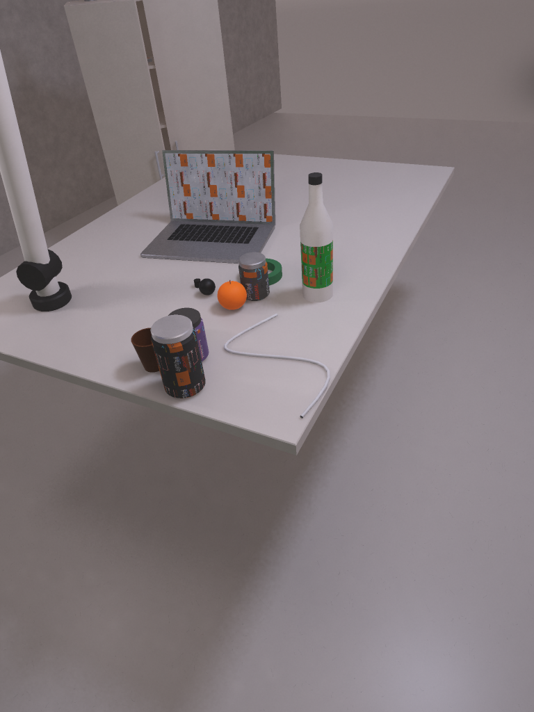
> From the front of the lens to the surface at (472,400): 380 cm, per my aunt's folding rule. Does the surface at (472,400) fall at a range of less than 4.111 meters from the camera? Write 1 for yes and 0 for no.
1
